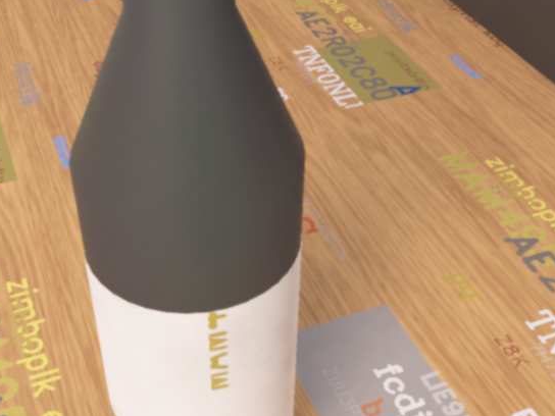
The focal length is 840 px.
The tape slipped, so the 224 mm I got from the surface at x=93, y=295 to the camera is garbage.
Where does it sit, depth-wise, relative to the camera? approx. 290 mm
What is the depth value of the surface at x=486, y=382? approx. 436 mm
